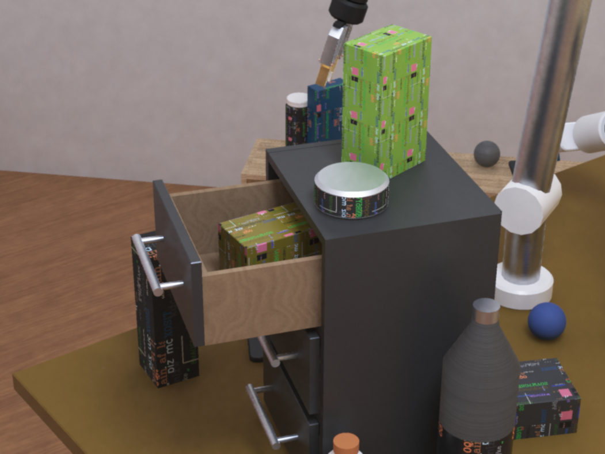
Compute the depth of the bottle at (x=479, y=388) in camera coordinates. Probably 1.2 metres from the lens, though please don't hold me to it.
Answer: Depth: 1.43 metres.
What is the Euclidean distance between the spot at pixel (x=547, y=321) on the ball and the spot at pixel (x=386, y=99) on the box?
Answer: It comes to 0.56 metres.
